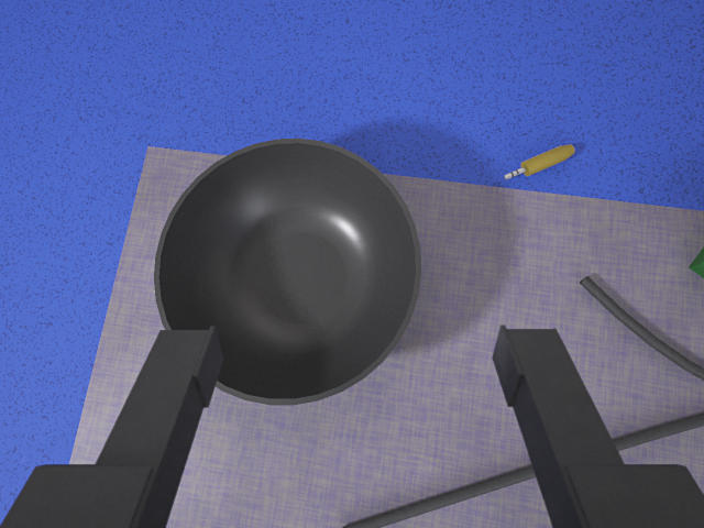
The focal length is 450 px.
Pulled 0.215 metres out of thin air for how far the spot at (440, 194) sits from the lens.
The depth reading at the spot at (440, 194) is 0.29 metres.
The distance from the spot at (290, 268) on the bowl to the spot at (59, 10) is 0.273 metres.
